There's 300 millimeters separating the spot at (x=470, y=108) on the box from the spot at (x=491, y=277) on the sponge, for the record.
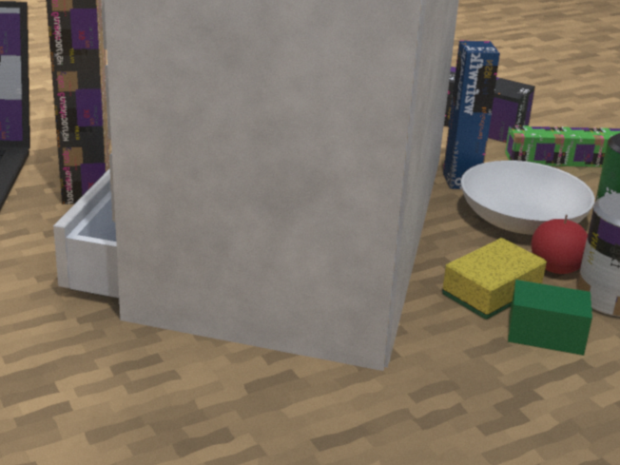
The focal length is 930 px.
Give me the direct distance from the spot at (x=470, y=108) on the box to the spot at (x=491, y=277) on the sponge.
Straight line: 300 millimeters.
